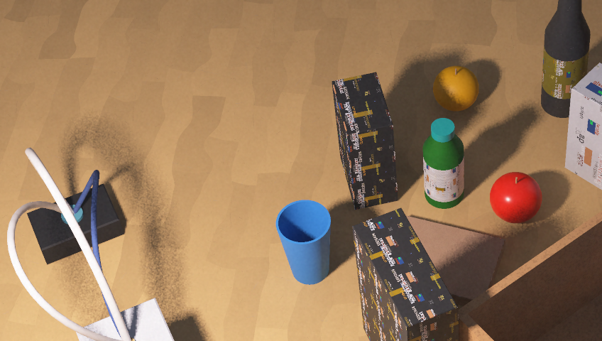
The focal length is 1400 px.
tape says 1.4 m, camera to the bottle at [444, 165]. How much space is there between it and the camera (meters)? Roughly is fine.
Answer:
1.4 m.
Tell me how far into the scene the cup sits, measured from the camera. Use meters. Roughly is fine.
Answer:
~1.4 m.
